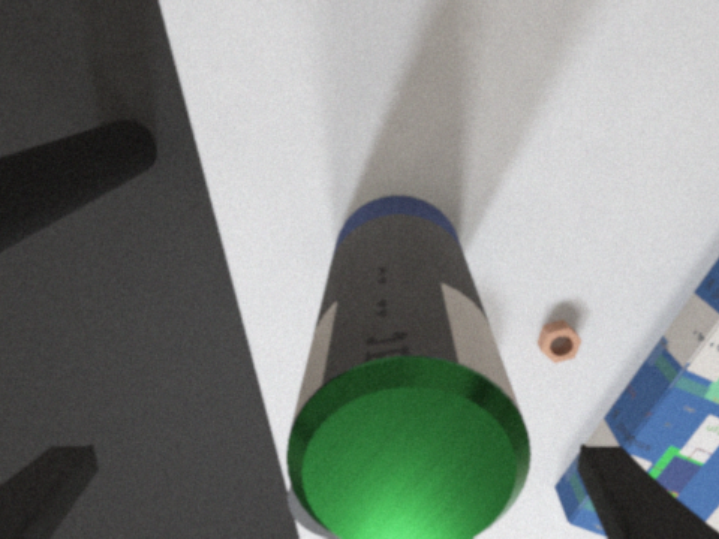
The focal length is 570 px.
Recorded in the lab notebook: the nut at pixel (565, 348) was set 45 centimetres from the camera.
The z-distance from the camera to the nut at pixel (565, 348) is 45 centimetres.
